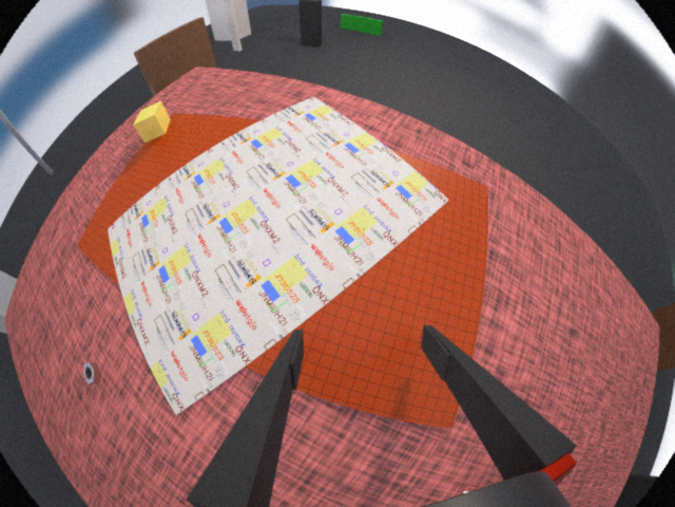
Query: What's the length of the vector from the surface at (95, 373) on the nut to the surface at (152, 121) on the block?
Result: around 11.6 in
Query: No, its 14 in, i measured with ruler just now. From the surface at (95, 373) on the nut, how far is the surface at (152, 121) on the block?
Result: 14 in
